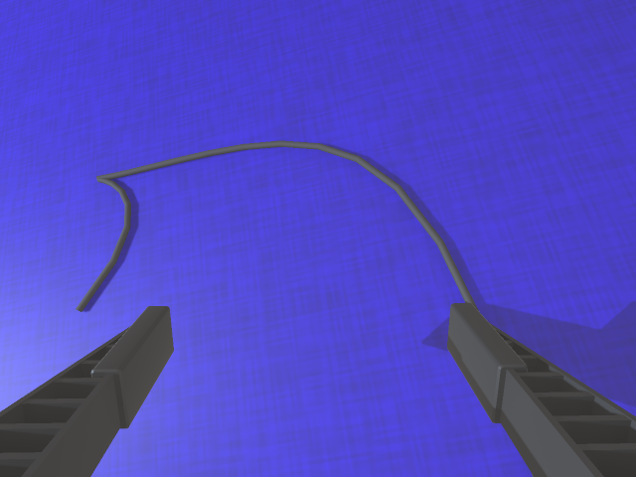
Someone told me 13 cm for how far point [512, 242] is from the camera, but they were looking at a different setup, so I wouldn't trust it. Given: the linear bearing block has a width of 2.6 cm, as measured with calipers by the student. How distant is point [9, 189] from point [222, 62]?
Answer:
14.7 cm
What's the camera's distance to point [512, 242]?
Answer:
18 cm
